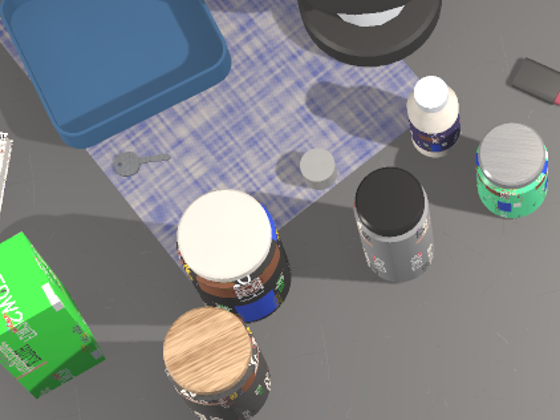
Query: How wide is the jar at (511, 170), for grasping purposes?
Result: 6 centimeters
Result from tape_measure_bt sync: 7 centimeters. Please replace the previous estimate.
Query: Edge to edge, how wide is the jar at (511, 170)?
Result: 7 centimeters
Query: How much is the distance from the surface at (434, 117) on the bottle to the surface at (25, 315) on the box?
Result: 46 centimeters
